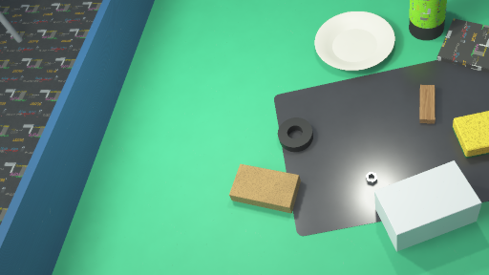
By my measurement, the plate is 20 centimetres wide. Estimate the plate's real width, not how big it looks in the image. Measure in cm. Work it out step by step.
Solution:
Physical span = 20.0 cm (given)
There's nothing to calculate: the width is 20.0 cm.
